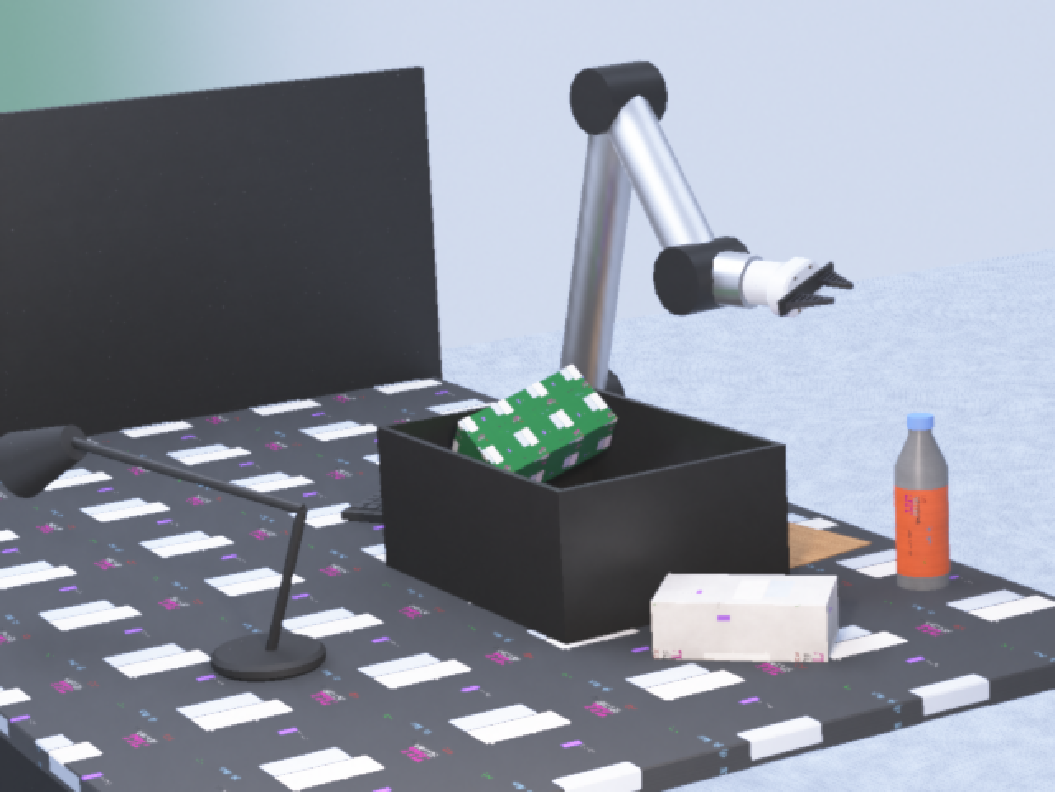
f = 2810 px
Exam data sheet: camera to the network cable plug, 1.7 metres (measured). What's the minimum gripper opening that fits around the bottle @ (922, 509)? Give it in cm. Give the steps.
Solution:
Depth ≈ 312.3 cm
Endpoints: (896, 502), (948, 501)
Size in the image = sqrt((948 - 896)^2 + (502 - 501)^2) = 52 px
Physical size = depth * size in the image / focal length = 312.3 * 52 / 2810 = 5.8 cm
